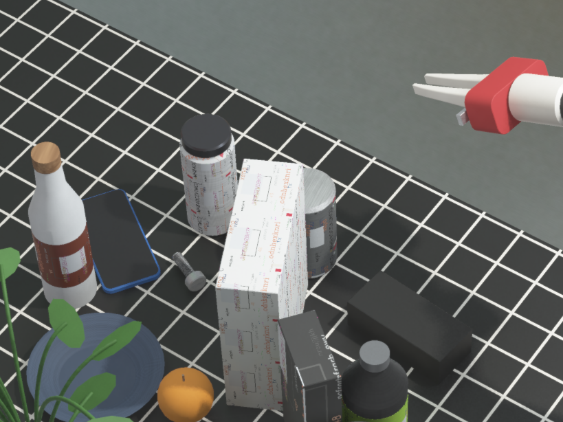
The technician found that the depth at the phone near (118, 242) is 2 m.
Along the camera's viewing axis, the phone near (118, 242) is 2 m out.
